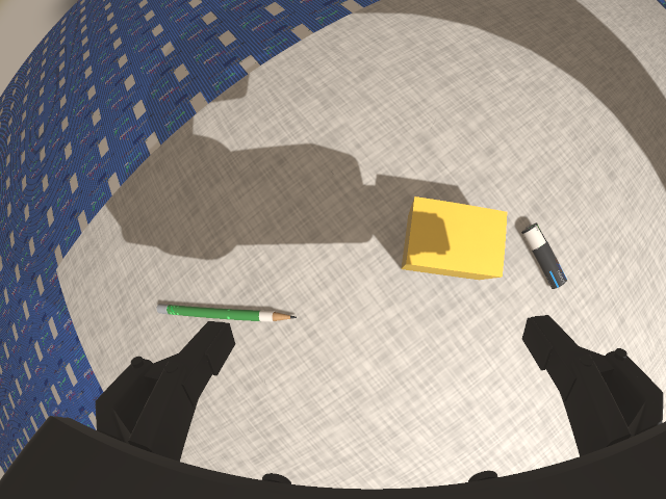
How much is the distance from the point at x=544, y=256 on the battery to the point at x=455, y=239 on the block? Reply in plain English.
The vector from the point at x=544, y=256 on the battery to the point at x=455, y=239 on the block has a length of 84 mm.
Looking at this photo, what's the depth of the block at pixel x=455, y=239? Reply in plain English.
Along the camera's viewing axis, the block at pixel x=455, y=239 is 169 mm out.
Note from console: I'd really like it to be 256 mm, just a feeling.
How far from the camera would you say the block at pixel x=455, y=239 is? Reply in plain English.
Relative to the camera, the block at pixel x=455, y=239 sits at a depth of 169 mm.
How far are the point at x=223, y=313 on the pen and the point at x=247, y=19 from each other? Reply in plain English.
The 3D distance between the point at x=223, y=313 on the pen and the point at x=247, y=19 comes to 1792 mm.
